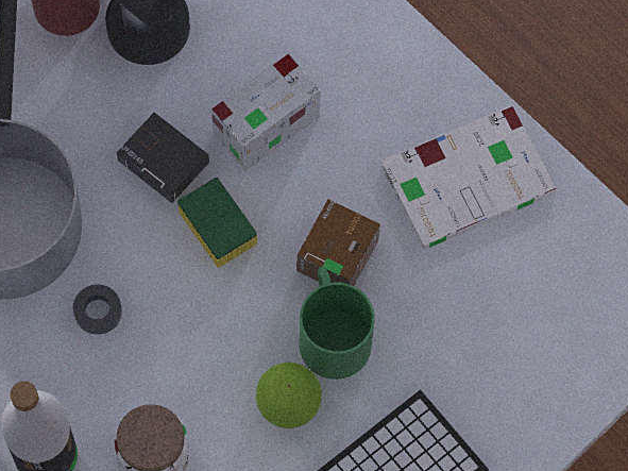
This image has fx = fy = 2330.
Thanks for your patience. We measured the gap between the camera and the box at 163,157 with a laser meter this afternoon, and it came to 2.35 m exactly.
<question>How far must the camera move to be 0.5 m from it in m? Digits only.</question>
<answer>1.85</answer>
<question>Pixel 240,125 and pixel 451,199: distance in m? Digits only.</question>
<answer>0.23</answer>
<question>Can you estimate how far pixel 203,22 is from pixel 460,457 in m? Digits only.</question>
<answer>0.53</answer>
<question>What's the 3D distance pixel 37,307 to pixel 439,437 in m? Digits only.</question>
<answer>0.42</answer>
